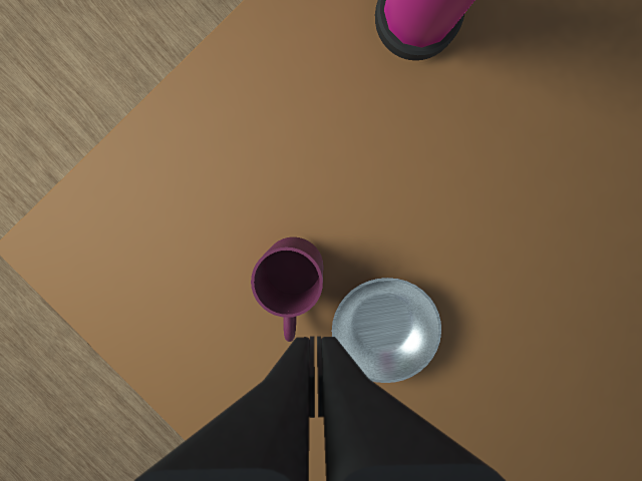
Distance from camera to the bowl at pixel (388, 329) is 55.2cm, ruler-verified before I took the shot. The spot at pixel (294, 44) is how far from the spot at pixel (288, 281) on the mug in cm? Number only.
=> 31.1
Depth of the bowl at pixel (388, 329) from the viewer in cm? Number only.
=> 55.2
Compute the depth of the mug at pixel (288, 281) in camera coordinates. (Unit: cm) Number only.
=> 54.5
